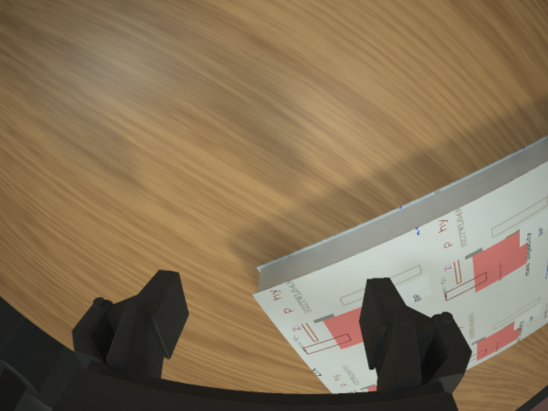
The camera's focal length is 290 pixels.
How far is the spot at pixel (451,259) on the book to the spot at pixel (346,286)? Around 58 mm
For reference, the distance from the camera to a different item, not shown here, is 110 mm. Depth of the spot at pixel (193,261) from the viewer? Around 167 mm
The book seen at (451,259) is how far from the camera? Around 130 mm
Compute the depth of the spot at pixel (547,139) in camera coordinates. Around 119 mm
